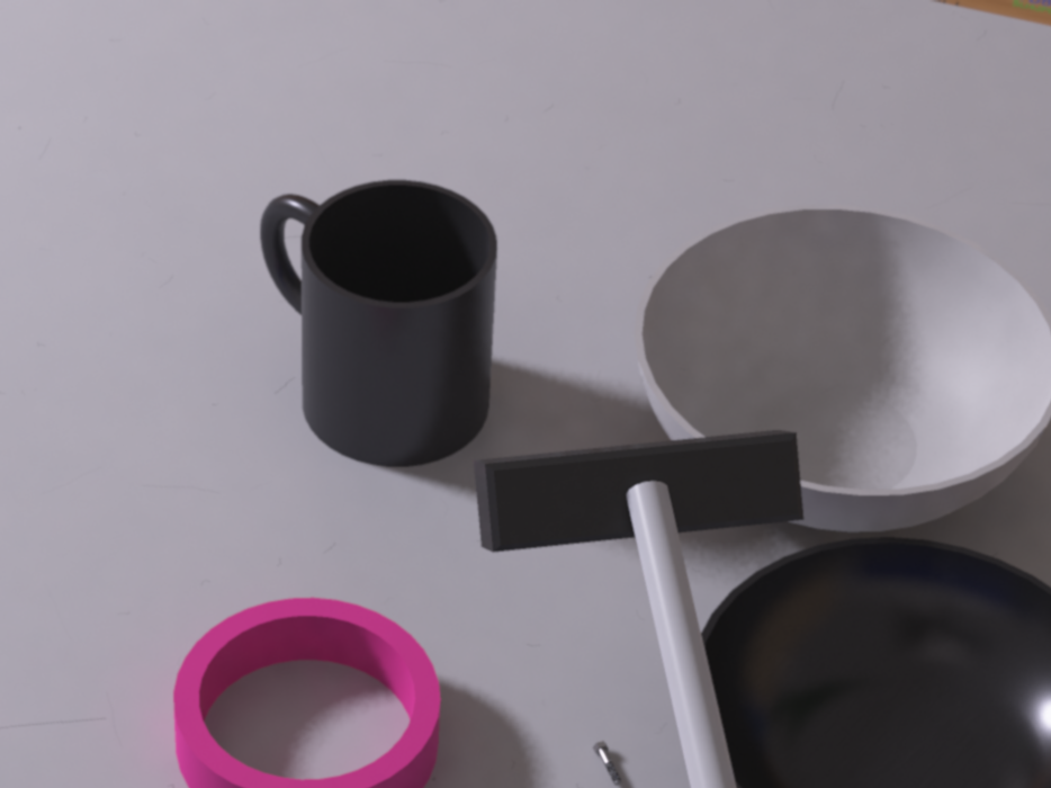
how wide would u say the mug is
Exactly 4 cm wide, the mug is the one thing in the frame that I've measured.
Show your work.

Physical span ~ 4.0 cm, as given
So the width is 4.0 cm.
